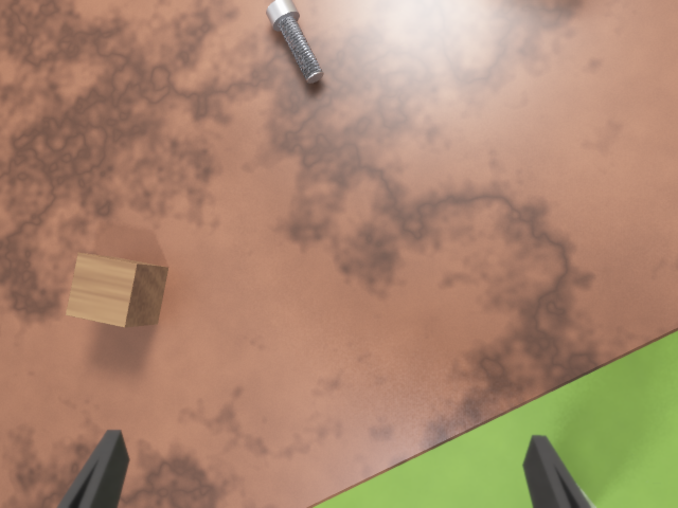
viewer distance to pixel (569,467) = 1114 mm
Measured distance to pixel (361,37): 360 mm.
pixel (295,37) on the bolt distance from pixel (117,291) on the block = 174 mm
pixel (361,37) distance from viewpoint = 360 mm
